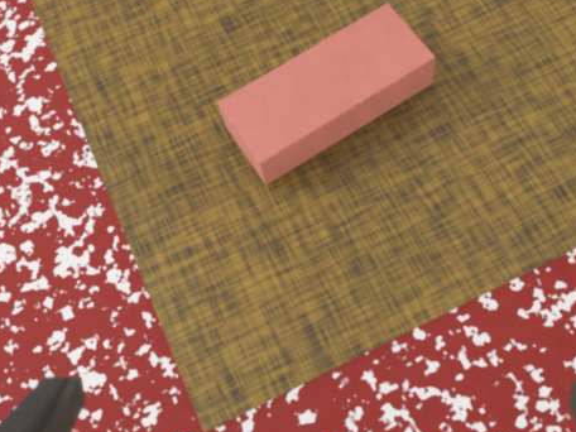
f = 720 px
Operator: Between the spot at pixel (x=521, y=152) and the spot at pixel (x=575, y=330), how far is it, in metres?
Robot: 0.08 m
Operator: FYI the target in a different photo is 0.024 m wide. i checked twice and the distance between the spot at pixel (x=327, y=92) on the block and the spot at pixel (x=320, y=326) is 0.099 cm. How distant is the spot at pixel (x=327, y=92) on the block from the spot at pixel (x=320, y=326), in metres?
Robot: I think there's been a mix-up: it looks like 0.099 m, not 0.099 cm.
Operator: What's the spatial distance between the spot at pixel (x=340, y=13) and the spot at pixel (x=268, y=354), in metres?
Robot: 0.168 m
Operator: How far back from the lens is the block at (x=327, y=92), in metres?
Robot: 0.306 m
